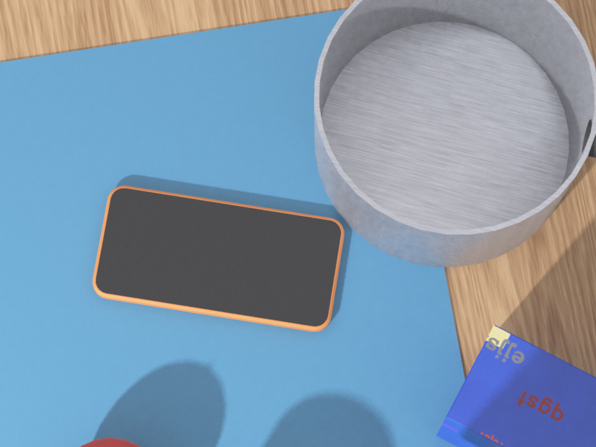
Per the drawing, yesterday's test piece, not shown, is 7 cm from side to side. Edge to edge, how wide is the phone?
7 cm
